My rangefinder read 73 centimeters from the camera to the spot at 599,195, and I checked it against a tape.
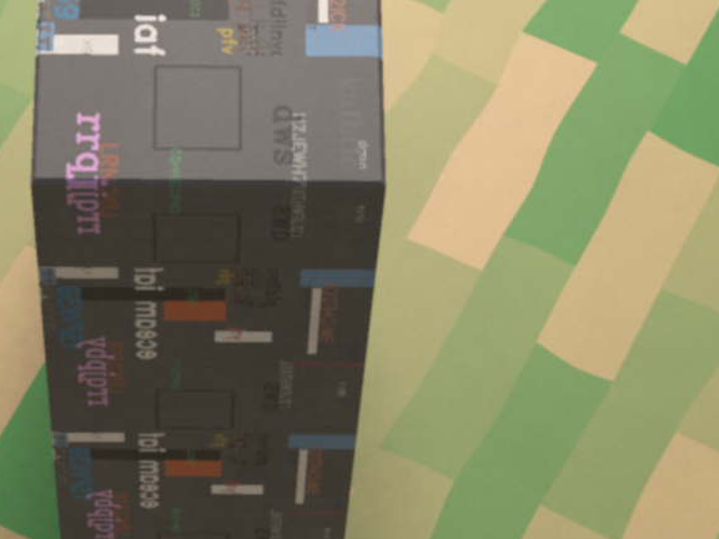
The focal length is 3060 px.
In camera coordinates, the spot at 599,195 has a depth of 73 centimeters.
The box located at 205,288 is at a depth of 45.2 centimeters.
